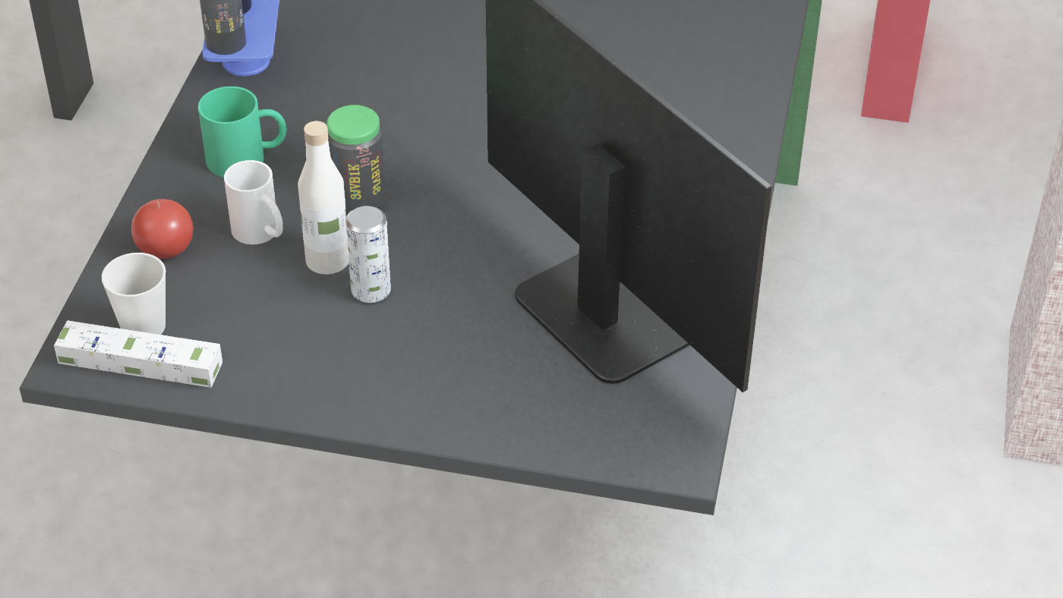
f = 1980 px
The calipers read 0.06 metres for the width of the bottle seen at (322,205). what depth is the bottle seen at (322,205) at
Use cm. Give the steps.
Real size: about 6.0 cm (given)
Edge pixels: (299, 199), (344, 195)
Size in the image = sqrt((344 - 299)^2 + (199 - 195)^2) = 45 px
Distance = focal length * real size / size in the image = 1980 * 6.0 / 45 = 264.0 cm
